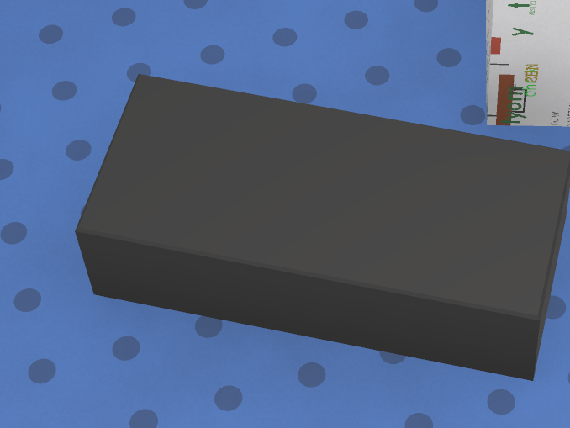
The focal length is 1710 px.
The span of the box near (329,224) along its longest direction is 0.125 m.
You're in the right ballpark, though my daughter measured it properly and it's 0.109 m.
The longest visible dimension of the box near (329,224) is 0.109 m.
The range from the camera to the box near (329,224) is 0.392 m.
